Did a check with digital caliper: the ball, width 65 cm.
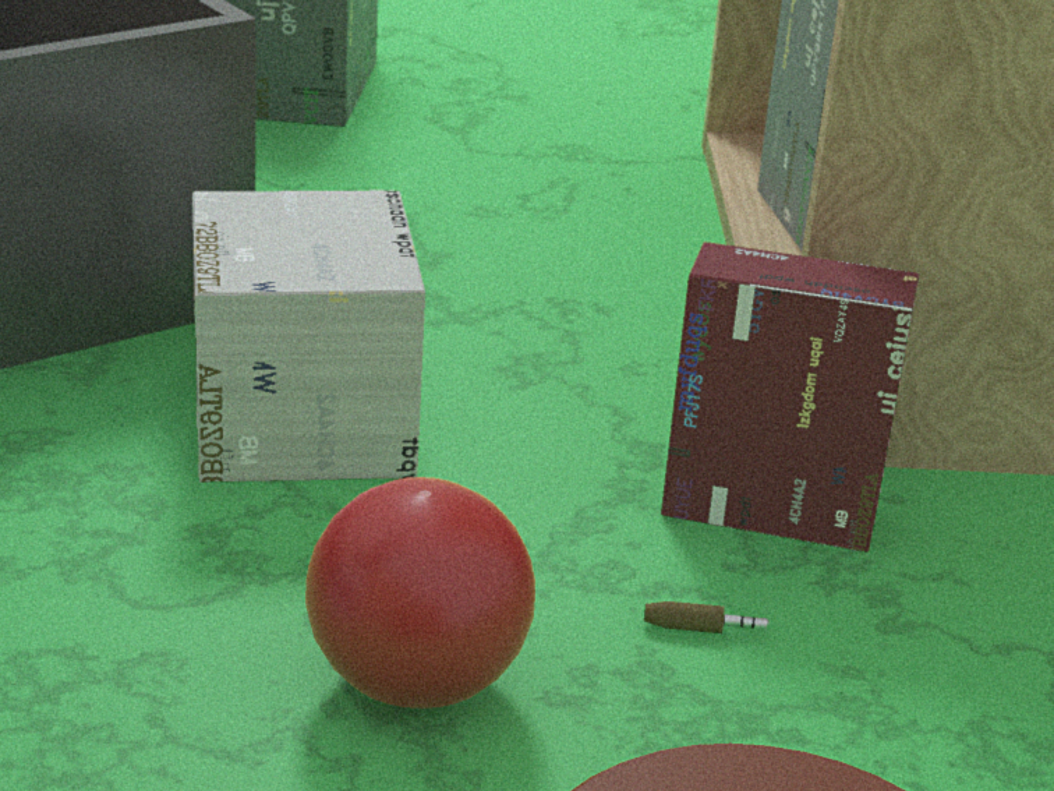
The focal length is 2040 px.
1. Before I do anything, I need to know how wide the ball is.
65 cm can't be right. It looks like about 65 millimetres.
